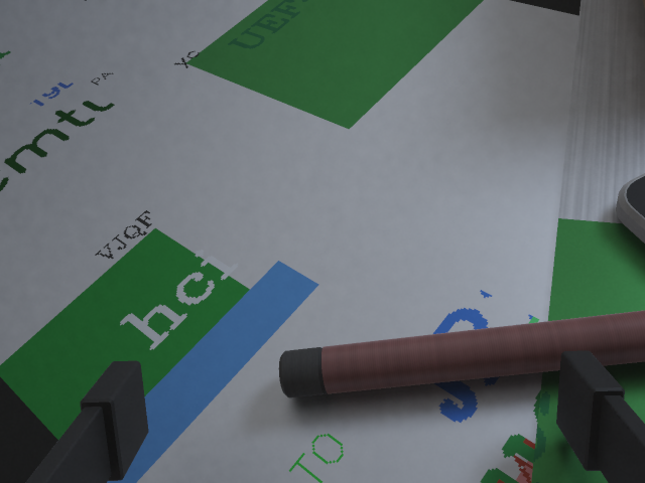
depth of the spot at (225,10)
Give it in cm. 32.1 cm.
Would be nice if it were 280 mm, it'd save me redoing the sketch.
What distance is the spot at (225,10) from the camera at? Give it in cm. 32.1 cm.
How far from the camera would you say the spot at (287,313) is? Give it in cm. 19.3 cm.
